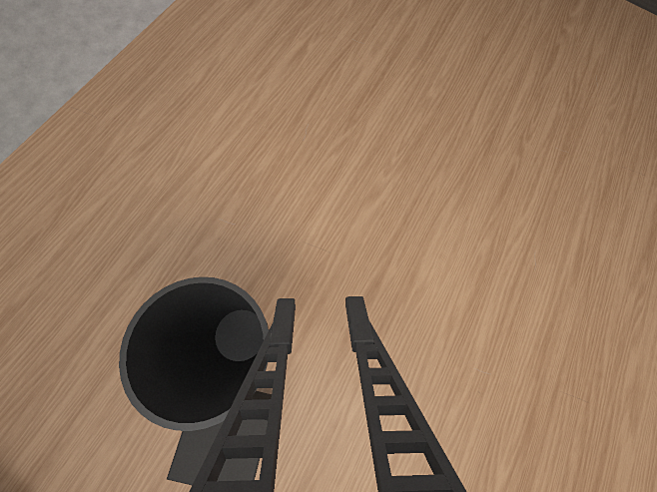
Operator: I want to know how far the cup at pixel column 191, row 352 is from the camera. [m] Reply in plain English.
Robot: It's about 0.181 meters away.
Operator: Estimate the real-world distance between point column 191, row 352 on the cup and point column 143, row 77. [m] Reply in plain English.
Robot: My estimate is 0.295 meters.
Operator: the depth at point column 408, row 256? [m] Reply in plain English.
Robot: The depth is 0.272 meters.
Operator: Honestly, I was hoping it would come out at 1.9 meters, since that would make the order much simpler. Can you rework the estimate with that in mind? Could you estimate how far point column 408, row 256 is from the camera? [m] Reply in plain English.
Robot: Estimated at 0.272 meters.
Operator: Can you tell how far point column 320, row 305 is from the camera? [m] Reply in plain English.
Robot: Roughly 0.249 meters.
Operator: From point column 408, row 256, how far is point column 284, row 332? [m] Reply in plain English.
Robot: About 0.182 meters apart.
